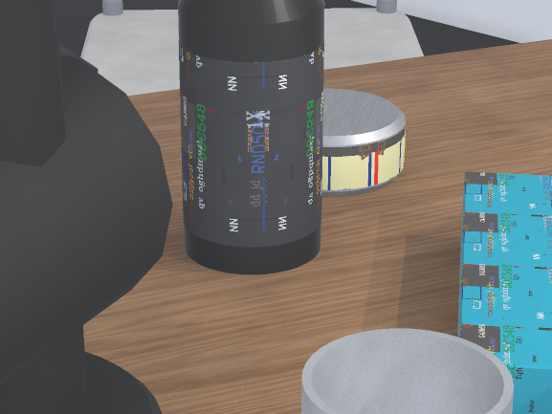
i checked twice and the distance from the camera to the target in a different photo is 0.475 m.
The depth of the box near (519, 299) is 0.629 m.
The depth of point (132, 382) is 0.574 m.
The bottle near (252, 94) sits 0.699 m from the camera.
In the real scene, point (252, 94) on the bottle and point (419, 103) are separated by 0.282 m, point to point.
